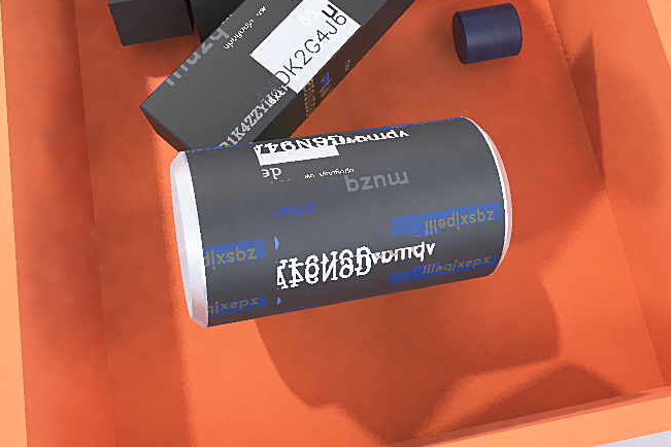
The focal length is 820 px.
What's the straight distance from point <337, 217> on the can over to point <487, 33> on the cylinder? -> 19.9cm
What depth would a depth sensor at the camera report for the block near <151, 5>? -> 44.9cm
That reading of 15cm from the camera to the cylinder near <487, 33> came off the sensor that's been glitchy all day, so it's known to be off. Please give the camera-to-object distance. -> 45.2cm
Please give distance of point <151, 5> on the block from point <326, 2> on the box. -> 13.3cm
